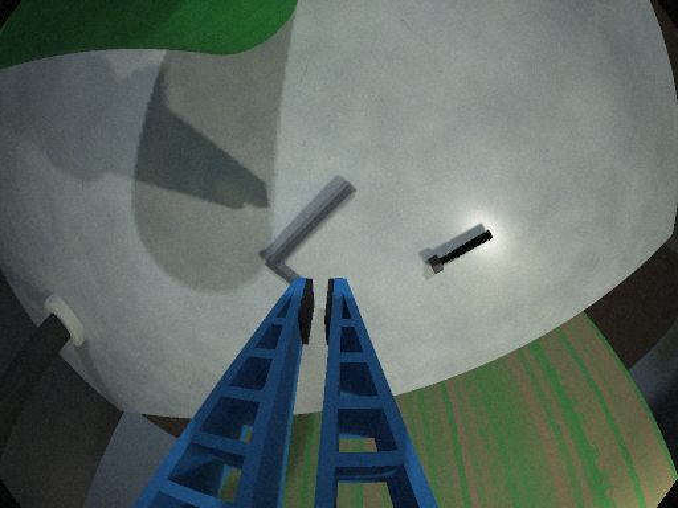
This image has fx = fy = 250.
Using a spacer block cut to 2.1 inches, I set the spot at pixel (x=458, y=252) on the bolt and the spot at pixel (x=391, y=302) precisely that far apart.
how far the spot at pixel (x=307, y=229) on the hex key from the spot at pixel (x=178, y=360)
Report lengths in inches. 8.5 inches
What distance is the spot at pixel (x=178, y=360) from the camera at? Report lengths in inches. 8.4 inches
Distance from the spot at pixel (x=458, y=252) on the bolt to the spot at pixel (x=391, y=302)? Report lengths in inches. 2.1 inches
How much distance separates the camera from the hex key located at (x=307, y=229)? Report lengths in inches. 5 inches
